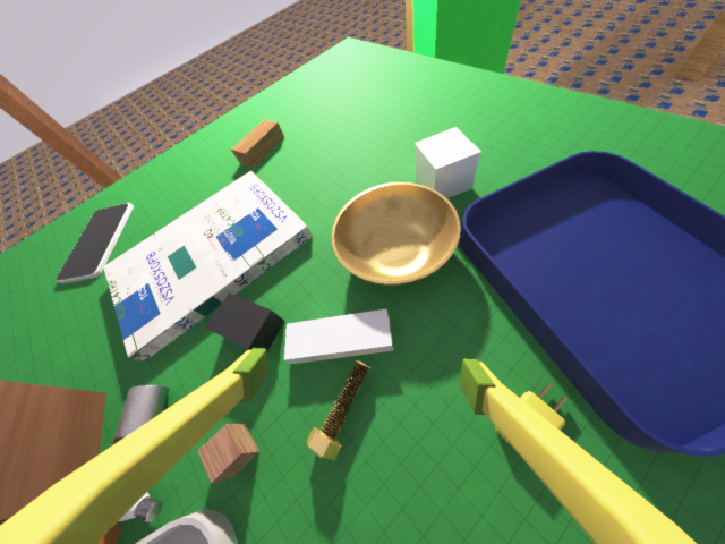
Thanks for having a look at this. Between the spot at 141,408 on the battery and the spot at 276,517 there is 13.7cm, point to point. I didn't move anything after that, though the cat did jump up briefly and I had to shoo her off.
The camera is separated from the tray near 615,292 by 21.9cm.
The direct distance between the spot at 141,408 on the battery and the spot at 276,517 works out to 13.7cm.
